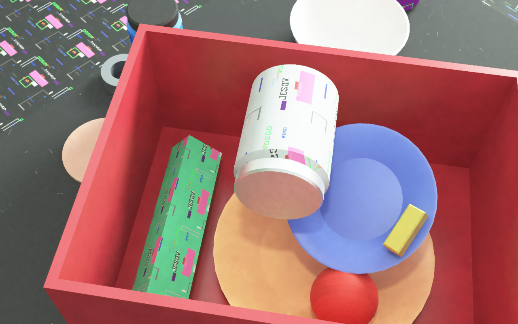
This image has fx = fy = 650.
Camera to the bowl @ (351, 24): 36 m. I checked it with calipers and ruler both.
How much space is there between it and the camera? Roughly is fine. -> I think there's been a mix-up: it looks like 36 inches, not 36 m.
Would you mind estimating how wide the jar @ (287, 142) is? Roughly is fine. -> 3 inches
